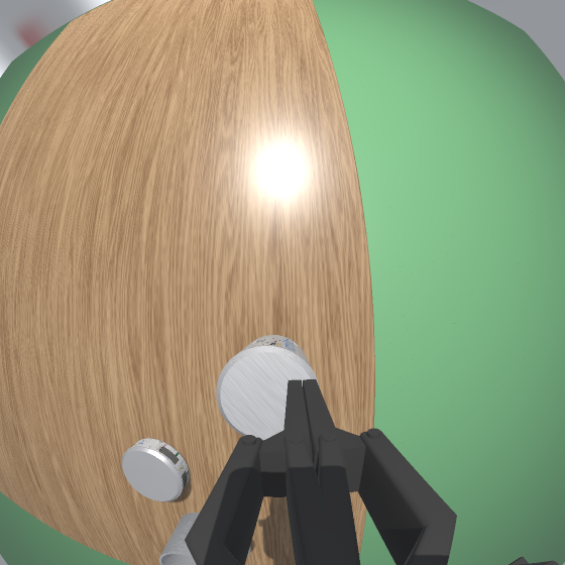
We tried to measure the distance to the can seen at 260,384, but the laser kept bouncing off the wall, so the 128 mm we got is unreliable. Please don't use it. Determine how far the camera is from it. 171 mm.
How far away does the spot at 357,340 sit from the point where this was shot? 282 mm.
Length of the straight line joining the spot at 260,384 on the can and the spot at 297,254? 162 mm.
